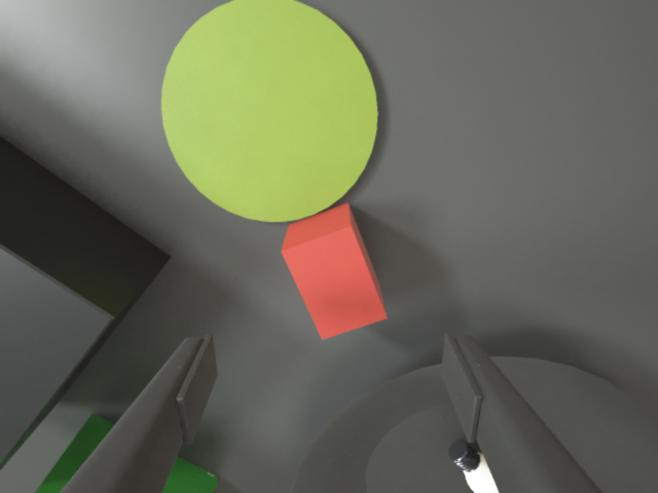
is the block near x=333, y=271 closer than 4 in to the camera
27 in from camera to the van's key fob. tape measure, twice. Nope.
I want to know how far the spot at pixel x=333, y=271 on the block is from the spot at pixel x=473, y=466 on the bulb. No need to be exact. Roughly 5 in.
